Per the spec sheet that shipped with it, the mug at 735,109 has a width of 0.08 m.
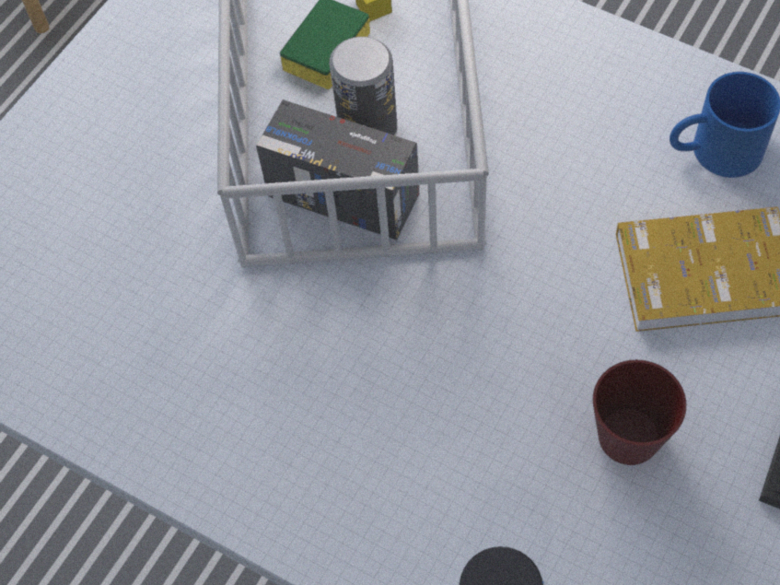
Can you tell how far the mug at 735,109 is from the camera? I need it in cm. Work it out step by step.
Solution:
Physical size ≈ 8.0 cm (as stated)
Endpoints: (703, 103), (767, 144)
Size in pixels = √((767 - 703)² + (144 - 103)²) = 76 px
Focal length ≈ 1260 px
Depth = focal length × physical size / size in pixels = 1260 × 8.0 / 76 = 132.6 cm
